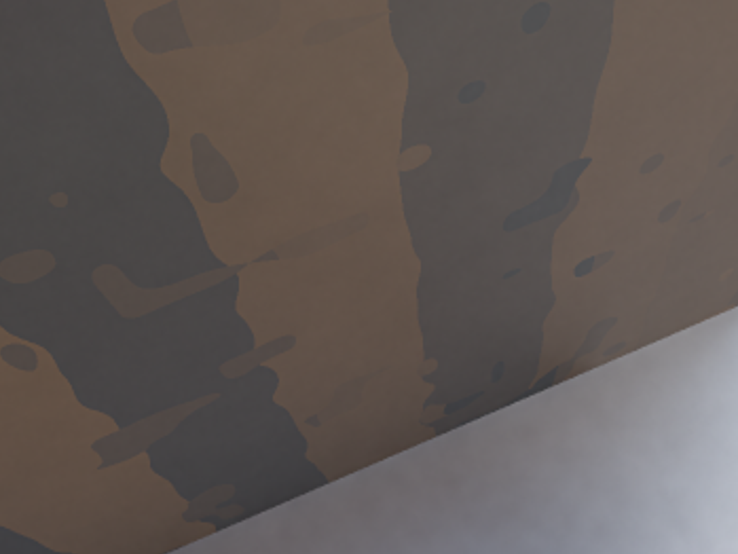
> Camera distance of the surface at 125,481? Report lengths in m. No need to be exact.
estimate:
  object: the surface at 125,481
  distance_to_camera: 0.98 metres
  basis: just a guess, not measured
0.85
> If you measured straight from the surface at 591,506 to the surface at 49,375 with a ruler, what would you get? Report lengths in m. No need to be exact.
0.69
